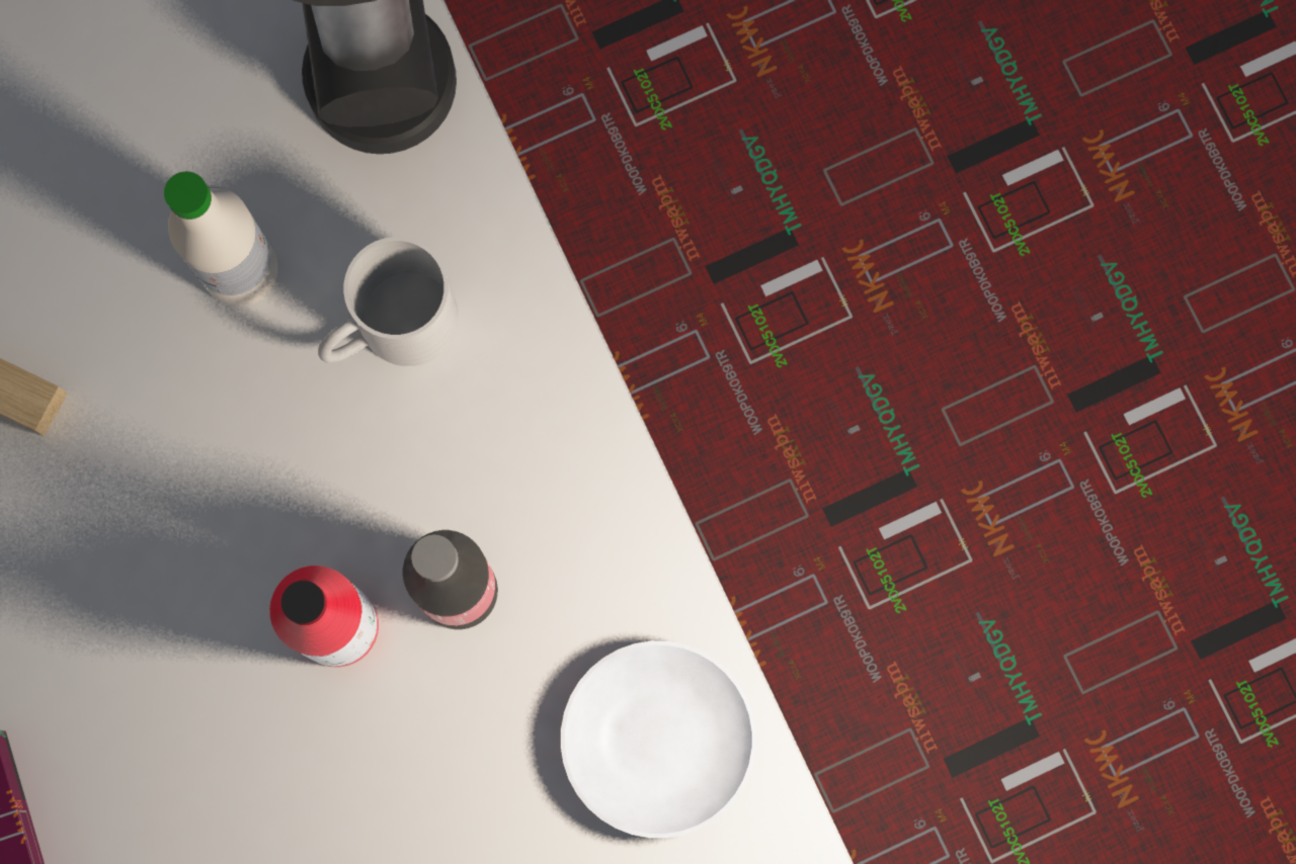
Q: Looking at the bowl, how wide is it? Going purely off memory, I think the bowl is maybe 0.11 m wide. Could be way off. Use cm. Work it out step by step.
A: Depth ≈ 181.6 cm
Opposite edges: (561, 739), (755, 739)
Size in the image = 755 - 561 = 194 px
Focal length ≈ 2430 px
Real size = depth · size in the image / focal length = 181.6 · 194 / 2430 = 14.5 cm
